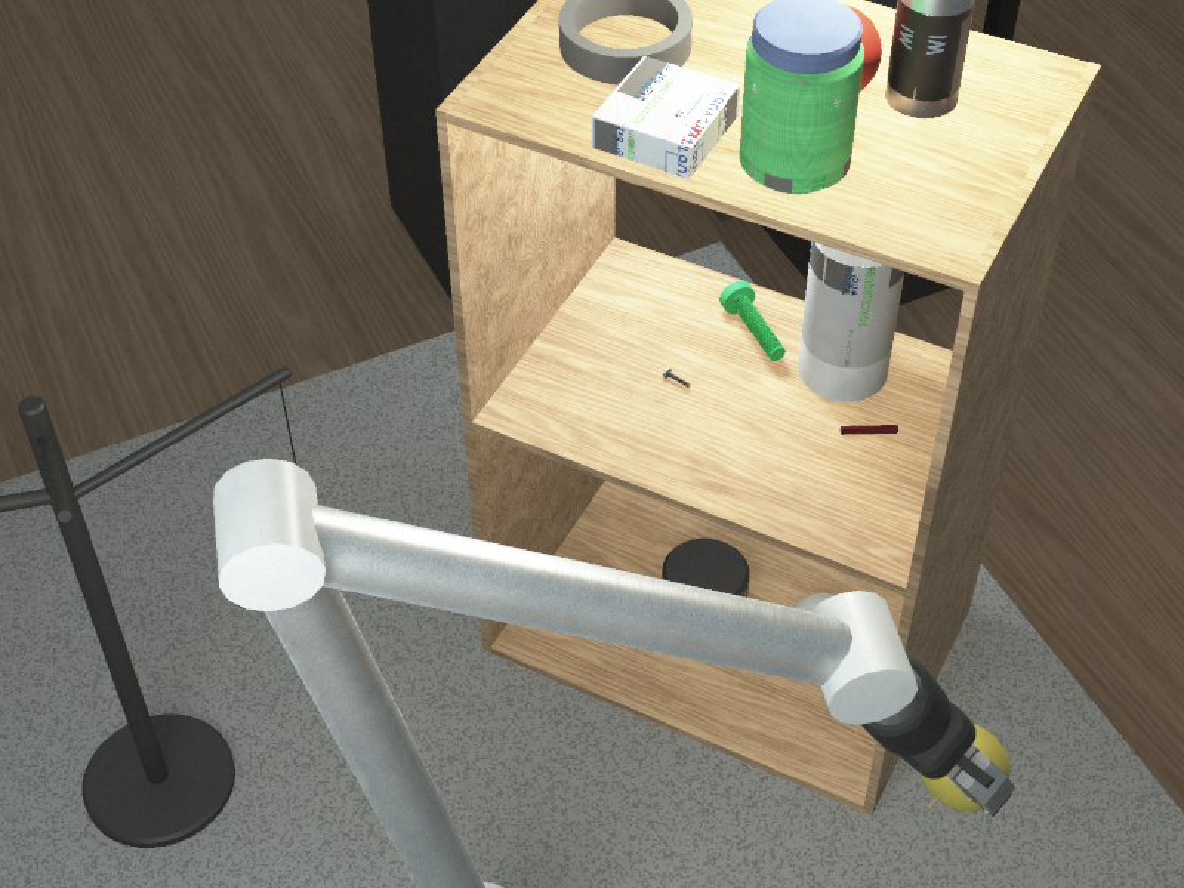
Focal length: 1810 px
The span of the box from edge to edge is 0.082 metres.
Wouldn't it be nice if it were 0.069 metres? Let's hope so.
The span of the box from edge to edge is 0.082 metres.
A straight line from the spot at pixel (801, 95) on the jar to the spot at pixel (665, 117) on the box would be 0.114 metres long.
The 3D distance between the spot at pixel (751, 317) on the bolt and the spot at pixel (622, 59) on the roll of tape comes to 0.343 metres.
